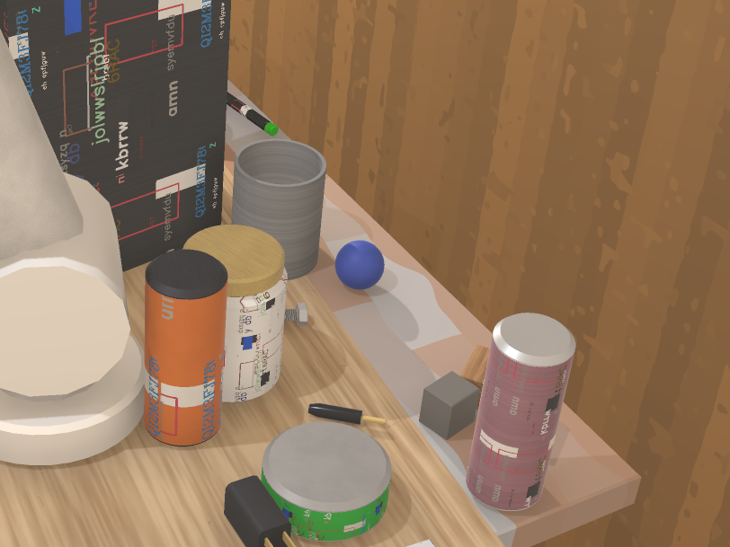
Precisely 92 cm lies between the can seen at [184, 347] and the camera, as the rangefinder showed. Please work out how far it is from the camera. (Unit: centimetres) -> 92 centimeters
